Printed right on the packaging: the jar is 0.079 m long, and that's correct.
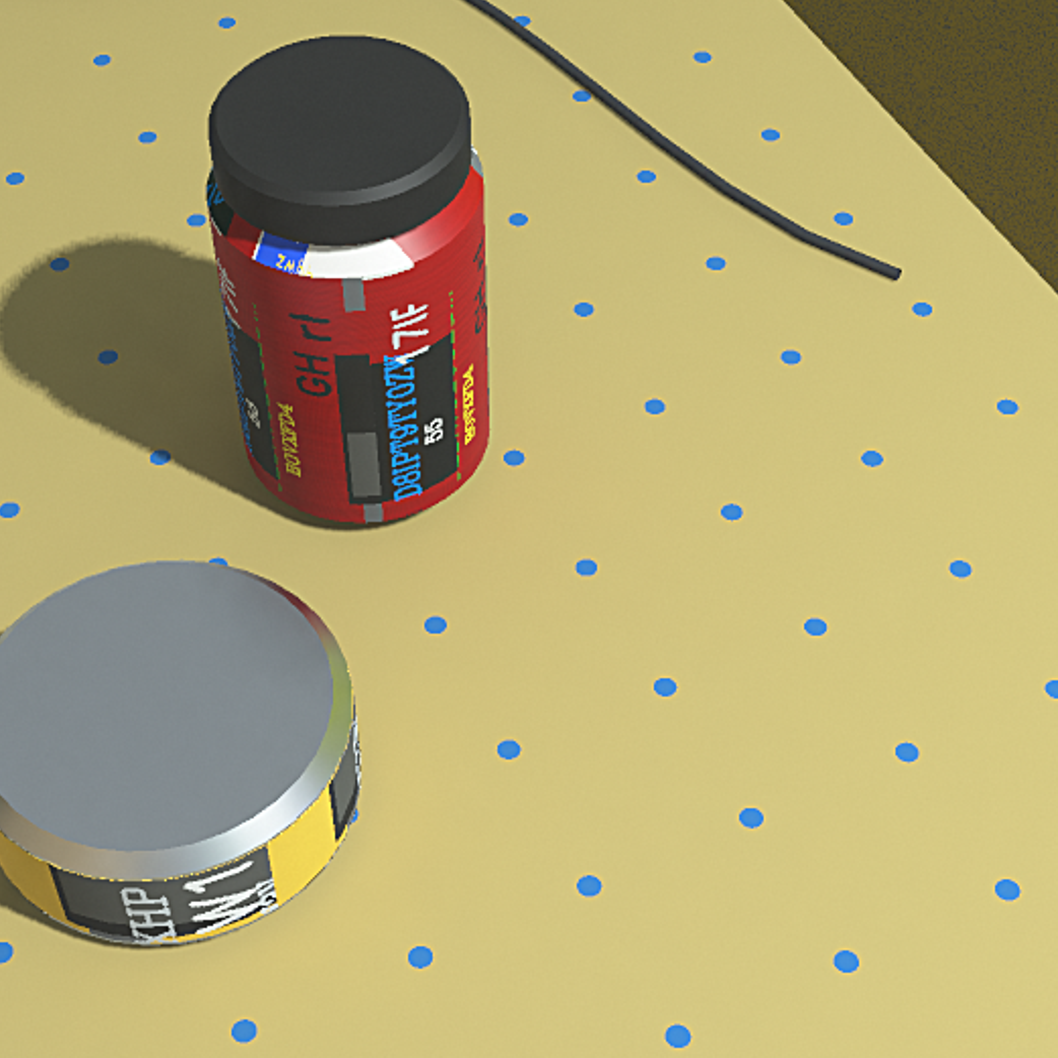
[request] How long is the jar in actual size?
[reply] 0.079 m.
